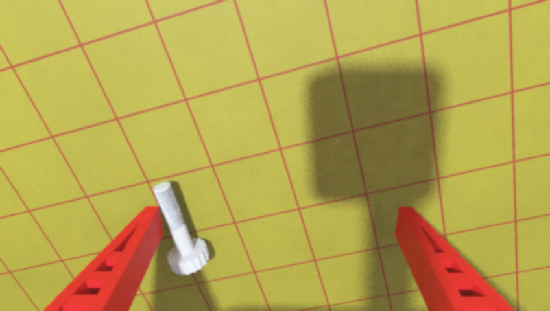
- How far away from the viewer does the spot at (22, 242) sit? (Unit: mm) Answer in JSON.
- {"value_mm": 148}
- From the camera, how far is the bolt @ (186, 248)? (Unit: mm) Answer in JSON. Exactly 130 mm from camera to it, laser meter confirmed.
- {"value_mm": 130}
